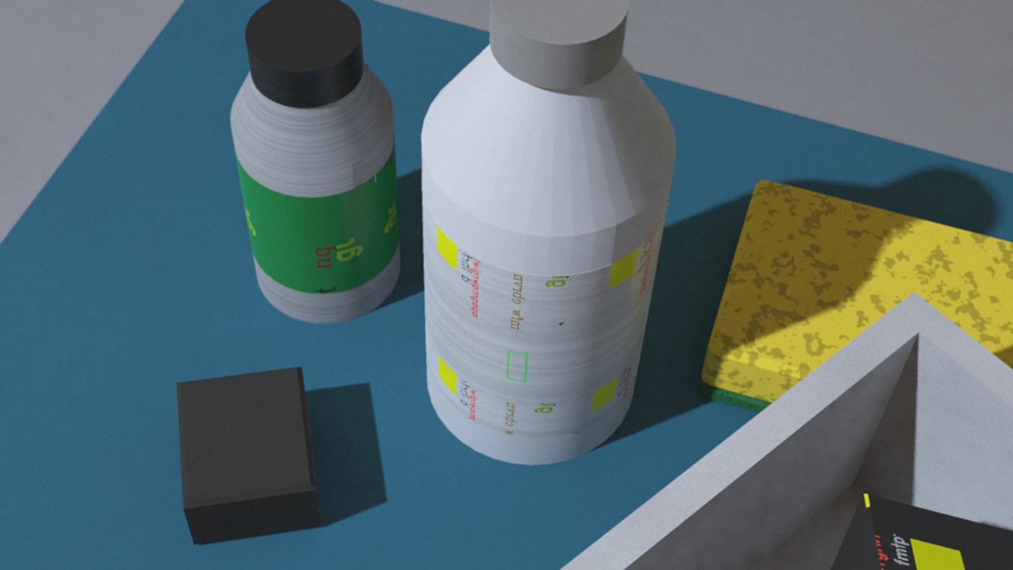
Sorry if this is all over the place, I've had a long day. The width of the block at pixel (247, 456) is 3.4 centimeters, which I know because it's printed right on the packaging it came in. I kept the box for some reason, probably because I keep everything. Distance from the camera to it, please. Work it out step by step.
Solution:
Real size ≈ 3.4 cm (given)
Endpoints: (181, 464), (312, 447)
Size in pixels = √((312 − 181)² + (464 − 447)²) = 132 px
Focal length ≈ 1440 px
Distance = focal length × real size / size in pixels = 1440 × 3.4 / 132 = 37.1 cm
